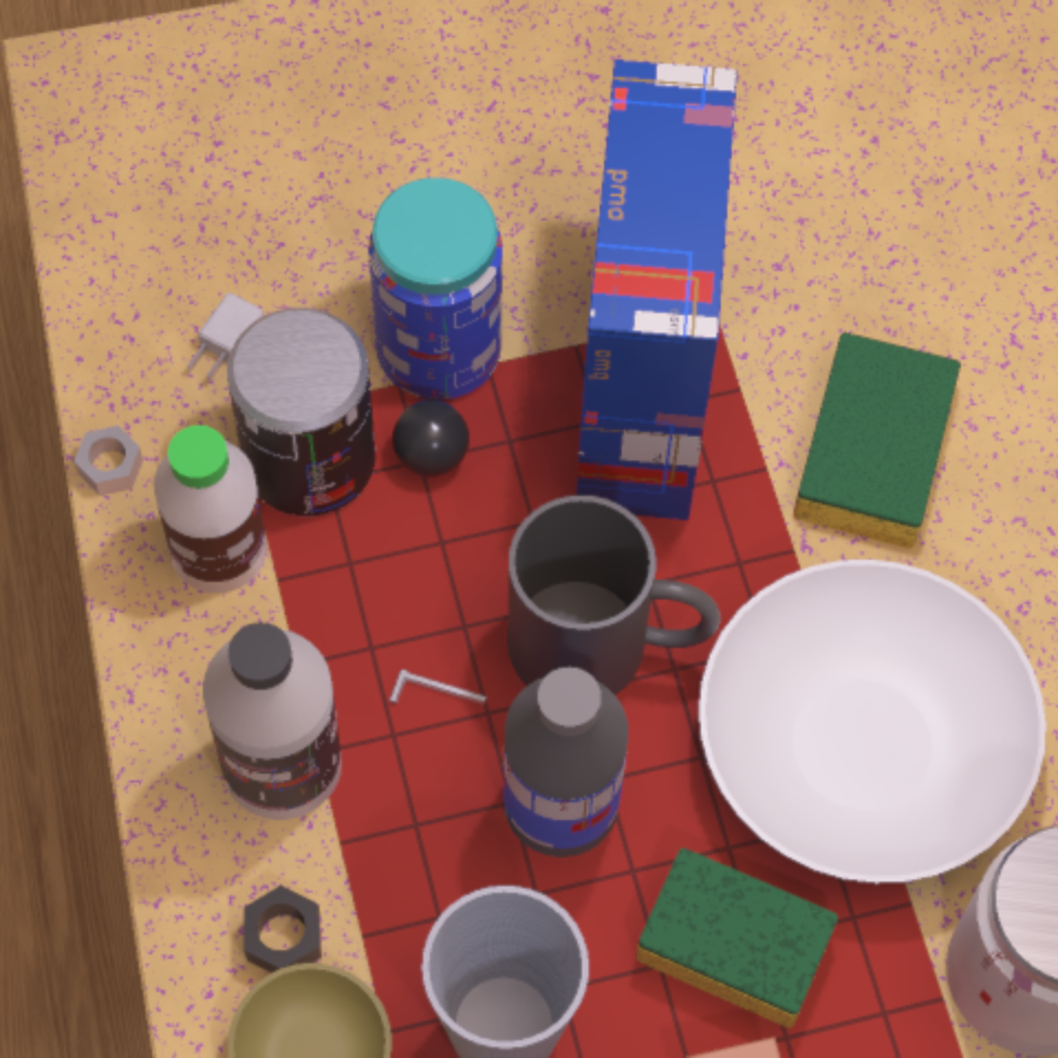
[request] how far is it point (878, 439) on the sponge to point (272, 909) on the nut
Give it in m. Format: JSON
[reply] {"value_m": 0.42}
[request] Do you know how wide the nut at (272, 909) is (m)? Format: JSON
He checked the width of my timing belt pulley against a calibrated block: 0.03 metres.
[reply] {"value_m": 0.04}
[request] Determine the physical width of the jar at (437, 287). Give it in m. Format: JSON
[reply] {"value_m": 0.07}
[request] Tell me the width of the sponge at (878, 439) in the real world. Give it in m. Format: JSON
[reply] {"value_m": 0.07}
